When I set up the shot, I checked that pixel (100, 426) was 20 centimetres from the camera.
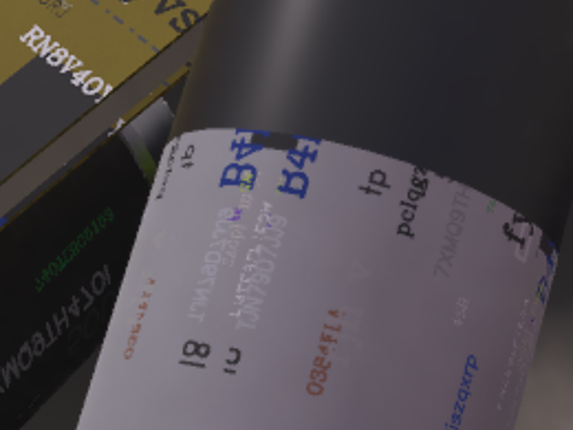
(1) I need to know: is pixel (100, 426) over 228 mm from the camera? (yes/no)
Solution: No.
